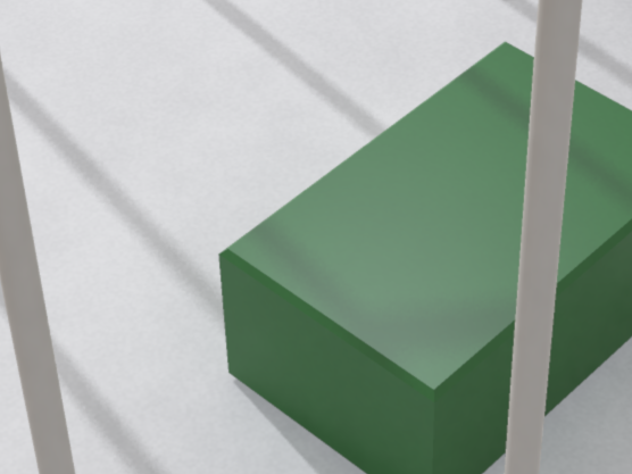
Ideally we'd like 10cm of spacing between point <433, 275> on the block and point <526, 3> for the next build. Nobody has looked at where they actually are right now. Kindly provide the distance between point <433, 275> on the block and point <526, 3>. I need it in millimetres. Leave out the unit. 96
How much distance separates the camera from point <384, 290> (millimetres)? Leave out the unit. 248
